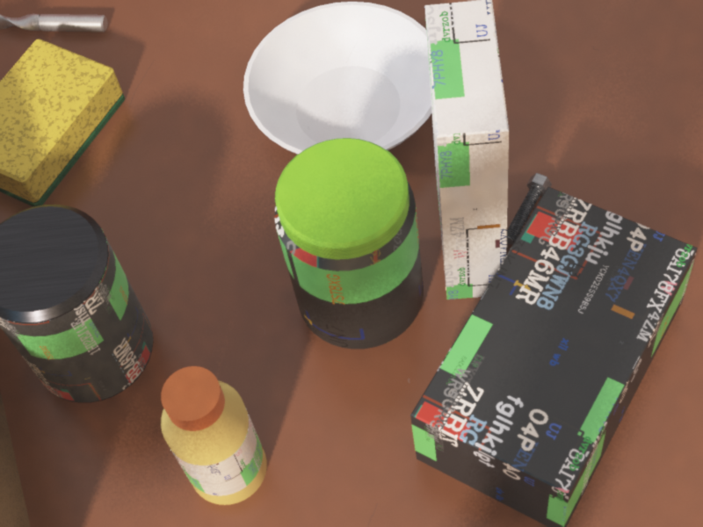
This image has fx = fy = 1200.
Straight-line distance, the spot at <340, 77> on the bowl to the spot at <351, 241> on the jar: 0.234 m.
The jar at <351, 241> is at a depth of 0.618 m.
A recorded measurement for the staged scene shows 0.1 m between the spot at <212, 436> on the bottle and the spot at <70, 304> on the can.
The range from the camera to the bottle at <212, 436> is 0.594 m.
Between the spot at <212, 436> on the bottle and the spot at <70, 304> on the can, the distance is 0.1 m.
